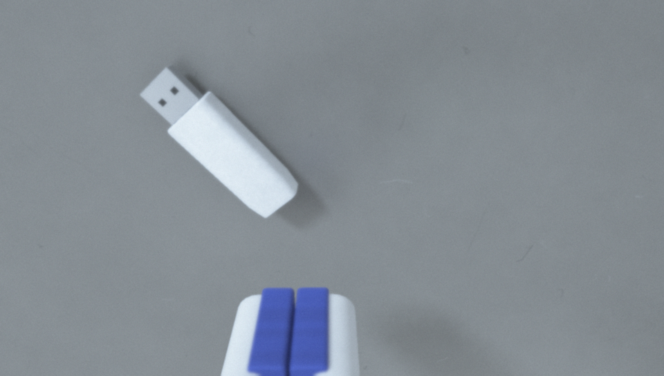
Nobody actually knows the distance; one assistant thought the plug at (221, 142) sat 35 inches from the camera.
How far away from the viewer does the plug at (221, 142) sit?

4.8 inches.

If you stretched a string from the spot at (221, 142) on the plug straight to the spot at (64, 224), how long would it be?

2.9 inches.

